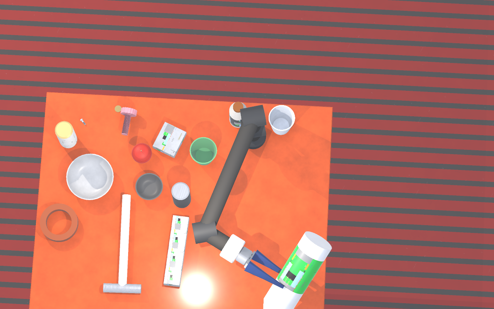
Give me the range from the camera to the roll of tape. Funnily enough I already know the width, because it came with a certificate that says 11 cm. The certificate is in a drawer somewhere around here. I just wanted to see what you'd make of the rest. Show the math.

True size ≈ 11.0 cm, as given
Endpoints: (45, 236), (72, 209)
Apparent size = √((72 - 45)² + (236 - 209)²) = 38 px
Focal length ≈ 1650 px
Depth = focal length × true size / apparent size = 1650 × 11.0 / 38 = 477.6 cm
